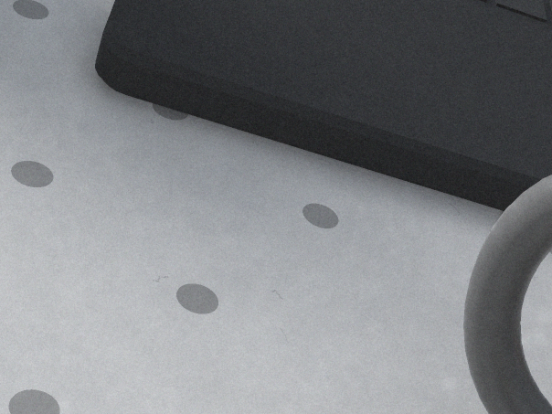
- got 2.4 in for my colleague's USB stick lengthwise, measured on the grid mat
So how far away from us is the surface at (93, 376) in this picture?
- The camera is 8.8 in from the surface at (93, 376).
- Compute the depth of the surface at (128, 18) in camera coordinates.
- 11.7 in from the camera.
